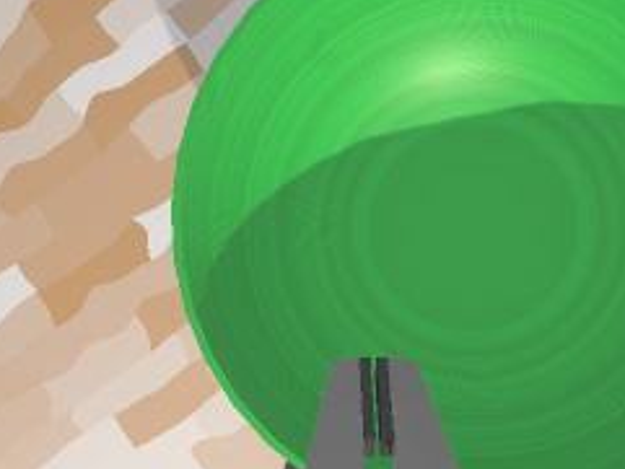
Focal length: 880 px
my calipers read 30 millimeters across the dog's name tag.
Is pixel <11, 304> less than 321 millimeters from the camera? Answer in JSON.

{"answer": false}

